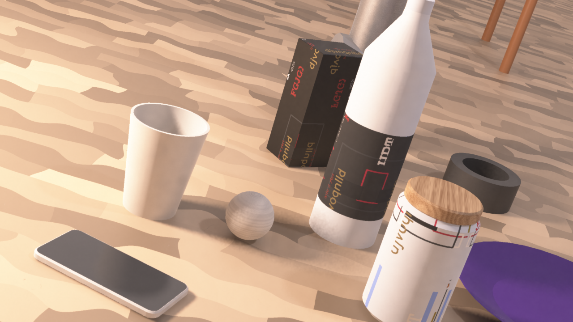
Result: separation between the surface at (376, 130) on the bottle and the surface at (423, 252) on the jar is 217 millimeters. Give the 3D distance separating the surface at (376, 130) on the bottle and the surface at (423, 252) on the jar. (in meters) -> 0.217 meters.
